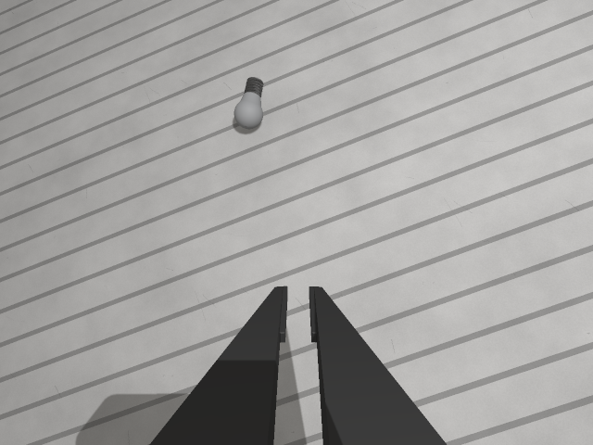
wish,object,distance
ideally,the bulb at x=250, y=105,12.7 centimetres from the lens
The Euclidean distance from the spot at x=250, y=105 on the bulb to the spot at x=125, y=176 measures 12.3 centimetres.
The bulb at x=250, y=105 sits 25.6 centimetres from the camera.
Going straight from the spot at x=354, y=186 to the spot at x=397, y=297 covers 8.3 centimetres.
